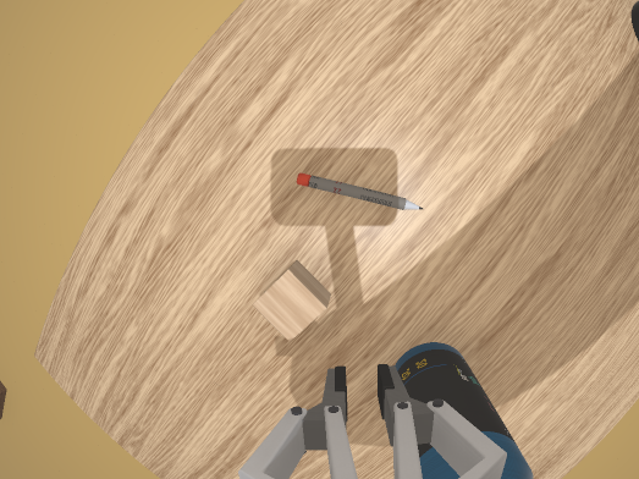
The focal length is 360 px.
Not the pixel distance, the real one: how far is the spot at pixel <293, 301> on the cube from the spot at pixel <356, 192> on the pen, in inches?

3.7

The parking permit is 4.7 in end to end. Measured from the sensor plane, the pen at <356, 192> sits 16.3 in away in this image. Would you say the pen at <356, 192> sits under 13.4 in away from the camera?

No

